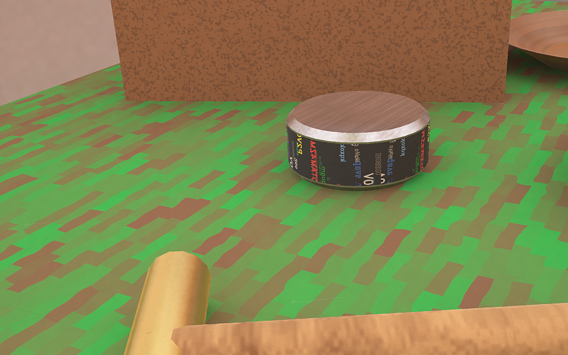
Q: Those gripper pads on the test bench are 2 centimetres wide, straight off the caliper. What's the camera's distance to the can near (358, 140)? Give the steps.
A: Physical size ≈ 8.2 cm
Opposite edges: (287, 141), (429, 141)
Apparent size = 429 − 287 = 142 px
Focal length ≈ 690 px
Depth = focal length × physical size ÷ apparent size = 690 × 8.2 ÷ 142 = 39.8 cm
